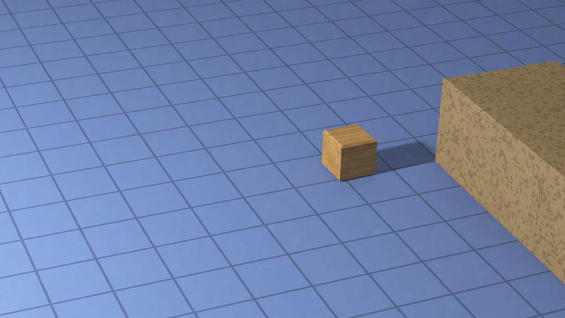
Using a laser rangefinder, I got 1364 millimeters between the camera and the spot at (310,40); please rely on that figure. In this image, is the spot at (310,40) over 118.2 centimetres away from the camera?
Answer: Yes
